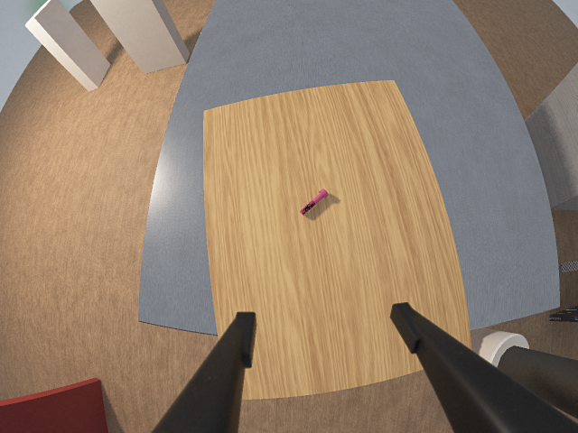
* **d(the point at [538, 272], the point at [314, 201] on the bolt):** 39.1 centimeters
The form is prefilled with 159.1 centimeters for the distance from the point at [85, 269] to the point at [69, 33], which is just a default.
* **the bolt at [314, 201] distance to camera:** 33.2 centimeters
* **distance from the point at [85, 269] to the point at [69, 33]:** 158.8 centimeters
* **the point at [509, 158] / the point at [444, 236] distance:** 21.6 centimeters
